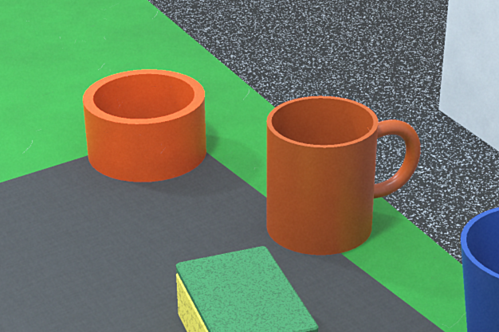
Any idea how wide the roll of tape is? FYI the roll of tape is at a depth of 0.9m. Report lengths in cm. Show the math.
Depth = 90.0 cm (from the question)
Endpoints: (85, 129), (204, 122)
Span in pixels = √((204 − 85)² + (129 − 122)²) = 119 px
Focal length ≈ 1220 px
Physical span = depth × span in pixels ÷ focal length = 90.0 × 119 ÷ 1220 = 8.8 cm
